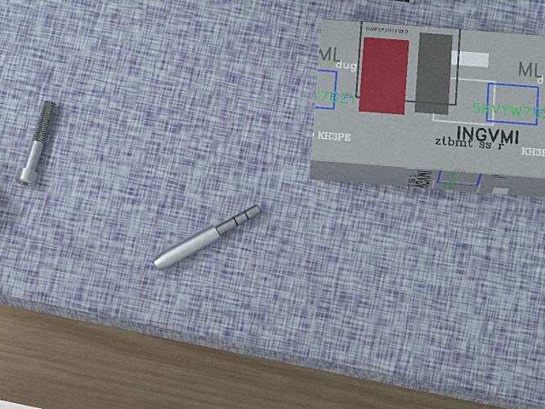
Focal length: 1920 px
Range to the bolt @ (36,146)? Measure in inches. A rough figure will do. 46 inches
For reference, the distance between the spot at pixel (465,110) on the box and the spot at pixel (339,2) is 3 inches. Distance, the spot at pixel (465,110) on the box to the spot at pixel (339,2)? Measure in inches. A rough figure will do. 3 inches
